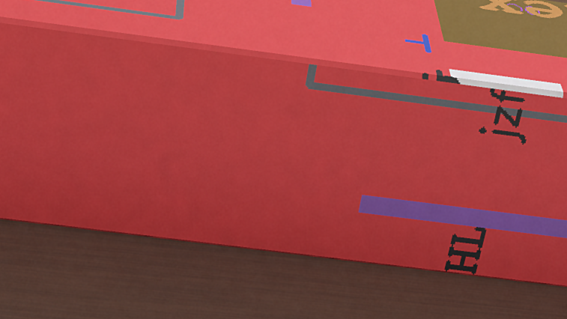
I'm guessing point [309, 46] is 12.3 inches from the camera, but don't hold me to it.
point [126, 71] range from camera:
12 inches
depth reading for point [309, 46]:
12.2 inches
